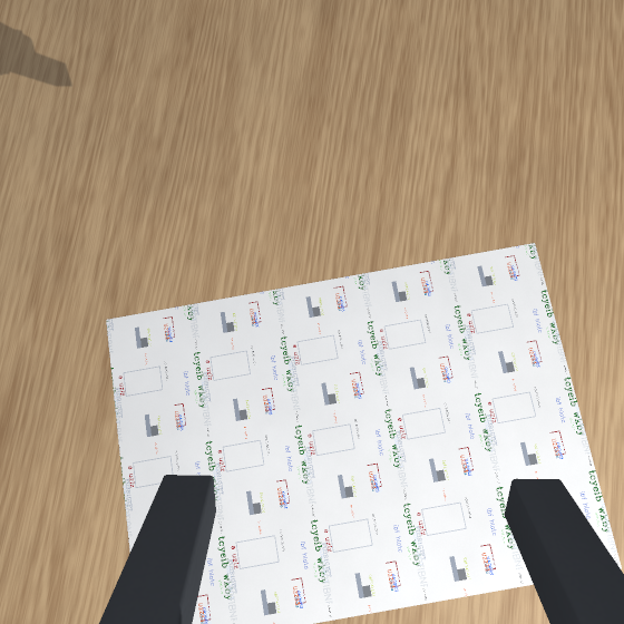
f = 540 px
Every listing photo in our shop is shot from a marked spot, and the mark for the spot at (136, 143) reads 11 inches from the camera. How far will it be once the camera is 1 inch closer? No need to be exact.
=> That would be 10 inches.
